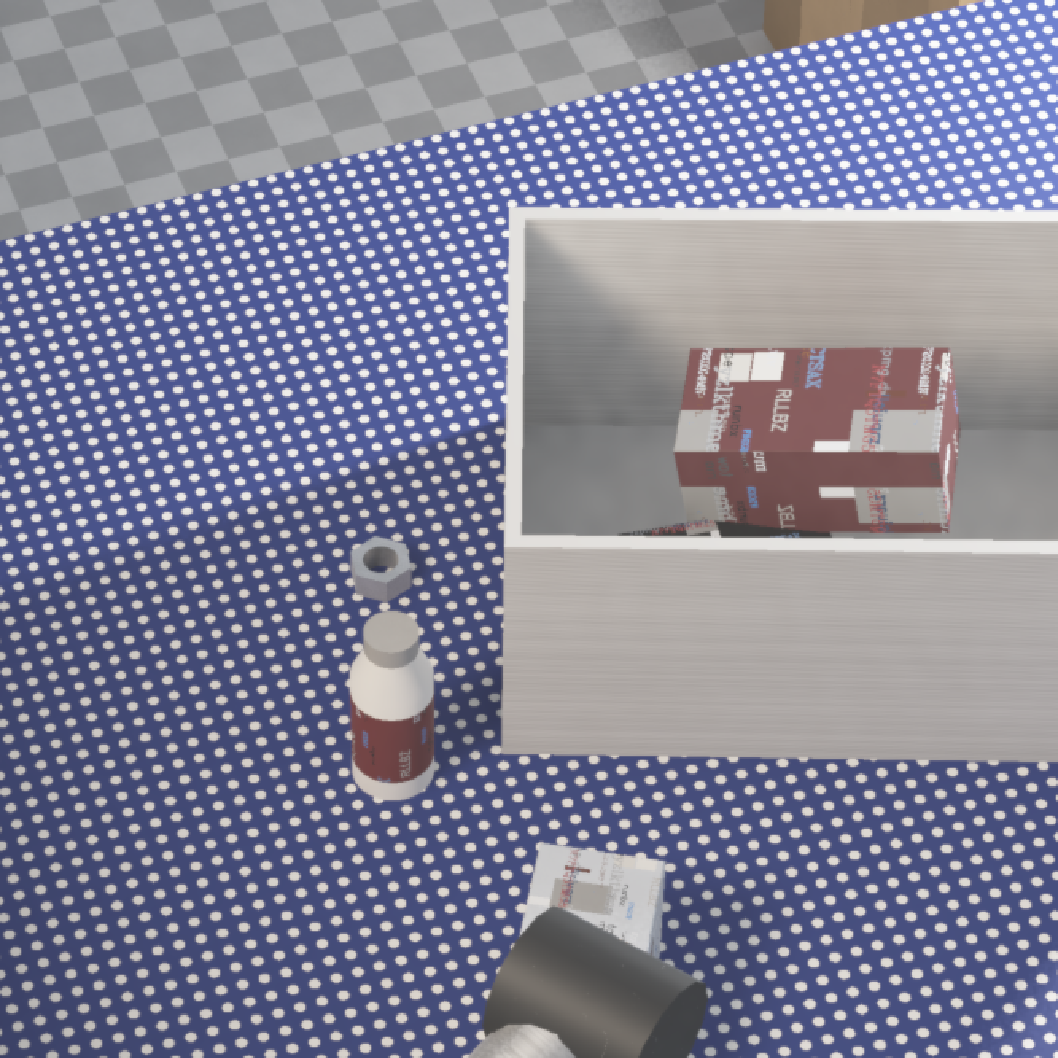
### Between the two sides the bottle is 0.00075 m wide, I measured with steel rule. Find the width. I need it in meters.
Roughly 0.04 m. The 0.00075 m figure must have the wrong number or unit.

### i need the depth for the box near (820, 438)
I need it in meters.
2.35 m

